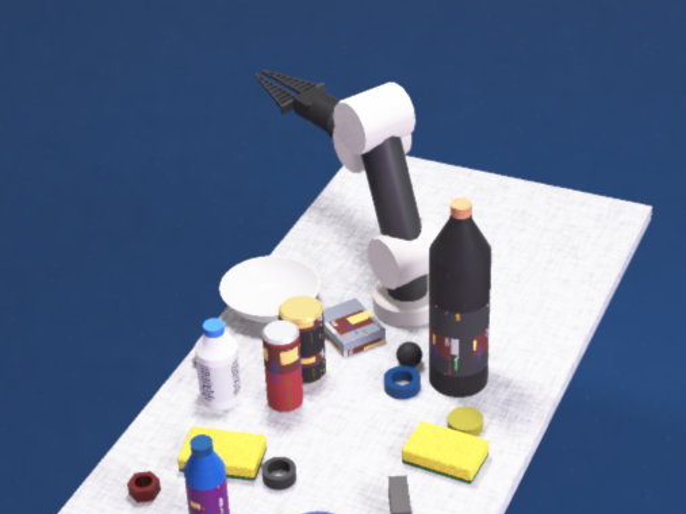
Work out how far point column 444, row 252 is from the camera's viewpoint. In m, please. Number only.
2.12

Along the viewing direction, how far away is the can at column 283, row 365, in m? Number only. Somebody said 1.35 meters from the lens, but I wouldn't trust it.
2.18

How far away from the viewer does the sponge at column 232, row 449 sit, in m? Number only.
2.14

